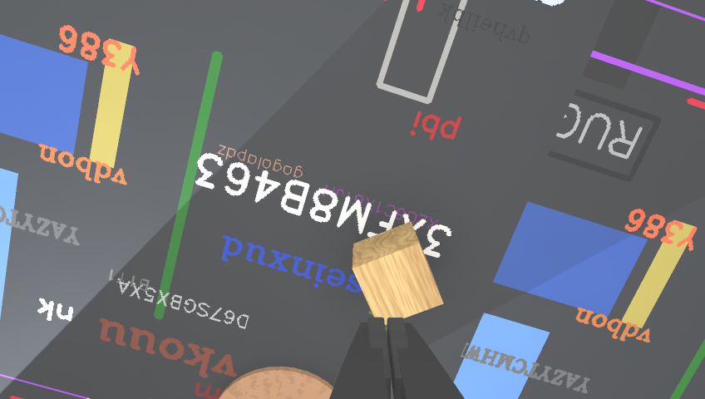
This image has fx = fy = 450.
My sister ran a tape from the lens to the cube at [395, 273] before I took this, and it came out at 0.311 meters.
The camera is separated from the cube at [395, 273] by 0.311 meters.
